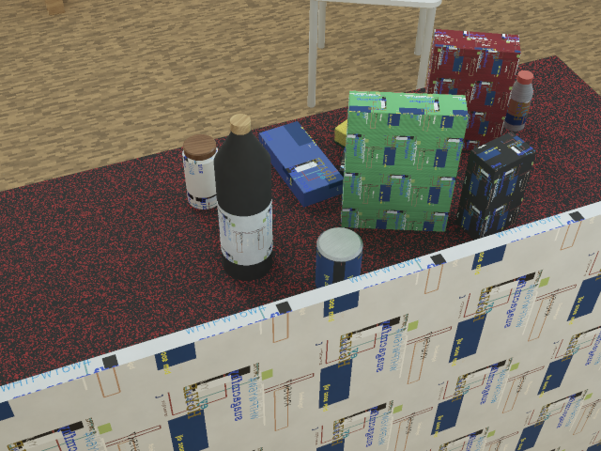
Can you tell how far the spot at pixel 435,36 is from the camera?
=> 1.49m.
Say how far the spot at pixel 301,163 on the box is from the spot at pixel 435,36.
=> 0.34m.
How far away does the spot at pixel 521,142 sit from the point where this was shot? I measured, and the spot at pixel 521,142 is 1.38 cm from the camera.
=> Roughly 1.38m. The 1.38 cm figure must have the wrong number or unit.
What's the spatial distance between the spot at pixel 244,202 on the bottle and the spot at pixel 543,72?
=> 0.9m.
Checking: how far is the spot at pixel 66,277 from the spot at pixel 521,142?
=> 0.81m.
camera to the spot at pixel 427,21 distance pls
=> 2.64m.
